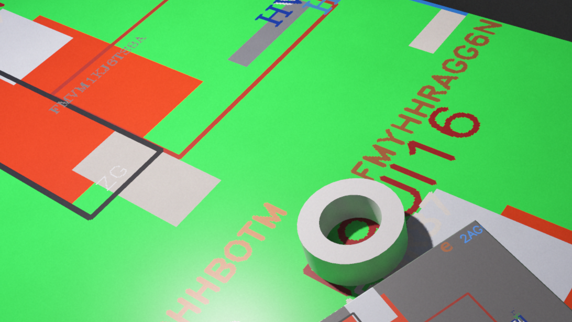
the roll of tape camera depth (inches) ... 14.8
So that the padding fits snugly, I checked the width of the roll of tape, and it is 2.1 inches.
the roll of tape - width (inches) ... 2.1
